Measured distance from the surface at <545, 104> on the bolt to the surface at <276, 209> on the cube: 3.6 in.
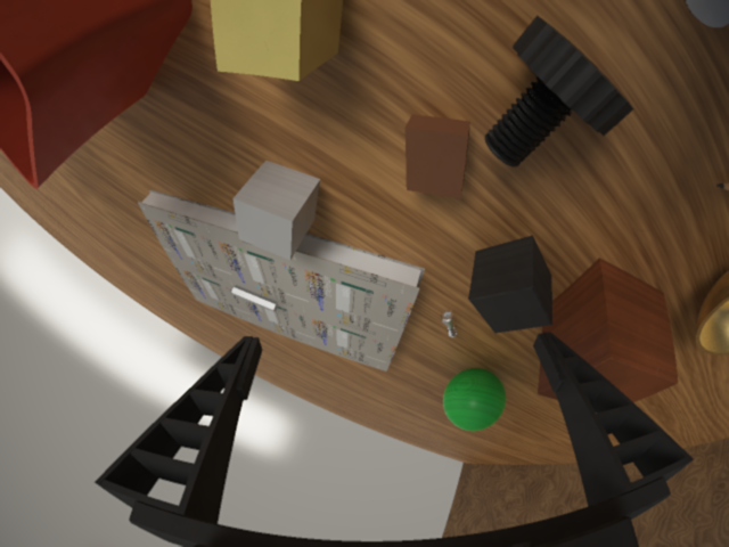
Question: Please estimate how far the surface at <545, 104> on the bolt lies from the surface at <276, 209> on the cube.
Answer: 3.6 in

